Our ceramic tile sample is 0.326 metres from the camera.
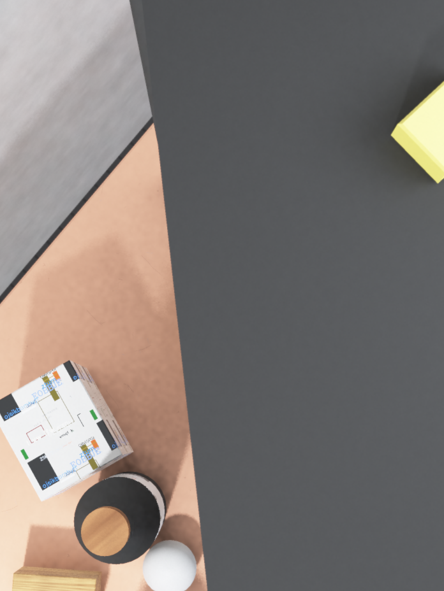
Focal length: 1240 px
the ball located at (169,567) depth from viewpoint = 0.965 metres
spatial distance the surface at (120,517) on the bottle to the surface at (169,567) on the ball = 0.197 metres
